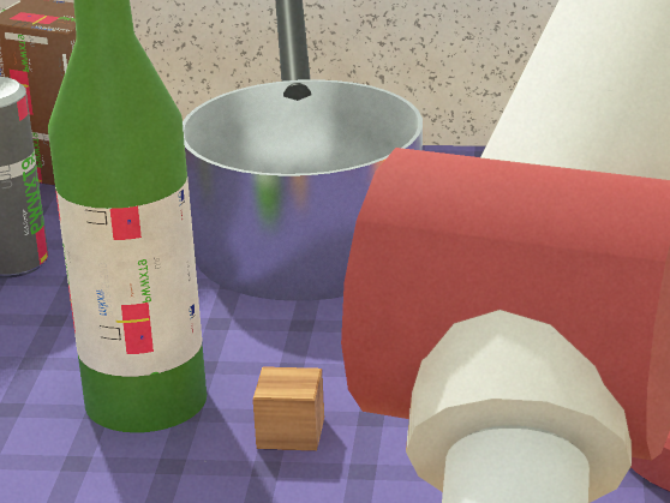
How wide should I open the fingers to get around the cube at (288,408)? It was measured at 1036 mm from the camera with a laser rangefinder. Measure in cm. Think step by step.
Depth = 103.6 cm (your figure)
Opposite edges: (253, 409), (323, 409)
Size in the image = 323 - 253 = 70 px
Focal length ~ 1700 px
Actual size = depth * size in the image / focal length = 103.6 * 70 / 1700 = 4.3 cm
